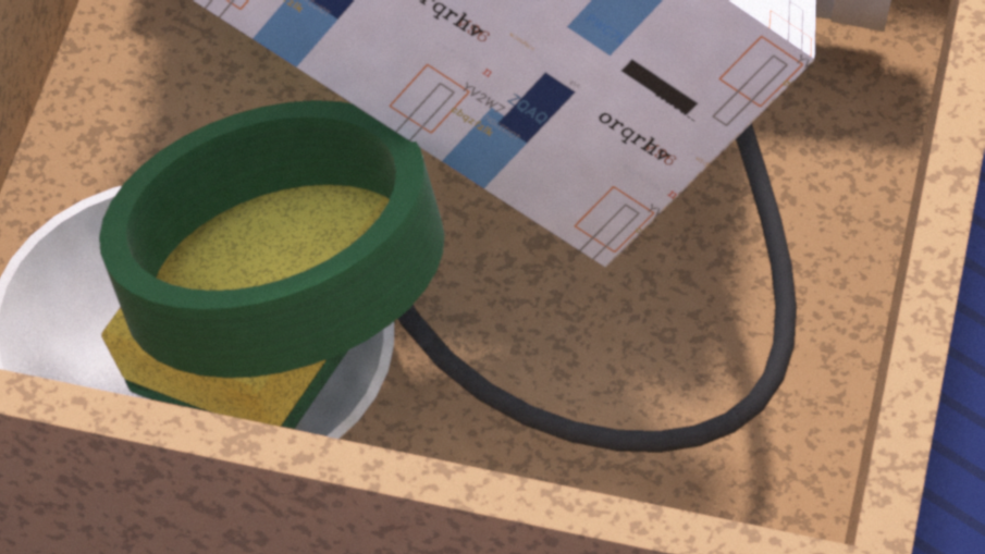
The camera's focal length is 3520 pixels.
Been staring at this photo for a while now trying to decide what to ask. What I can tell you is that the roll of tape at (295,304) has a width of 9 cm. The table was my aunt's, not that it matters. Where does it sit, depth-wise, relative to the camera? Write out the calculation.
True span = 9.0 cm (from the question)
Endpoints: (117, 298), (429, 180)
Span in the image = sqrt((429 - 117)^2 + (298 - 180)^2) = 334 px
Depth = focal length * true span / span in the image = 3520 * 9.0 / 334 = 94.9 cm
